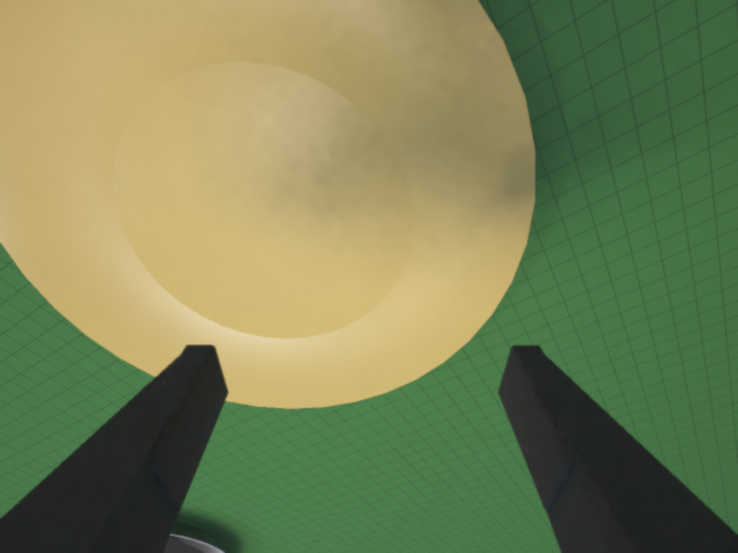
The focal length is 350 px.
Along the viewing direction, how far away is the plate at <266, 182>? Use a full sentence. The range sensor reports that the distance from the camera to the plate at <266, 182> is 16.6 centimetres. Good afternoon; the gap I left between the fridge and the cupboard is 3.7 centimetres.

Relative to the camera, the plate at <266, 182> sits at a depth of 16.6 centimetres.

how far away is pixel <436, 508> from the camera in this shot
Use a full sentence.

In camera coordinates, pixel <436, 508> has a depth of 34.6 centimetres.

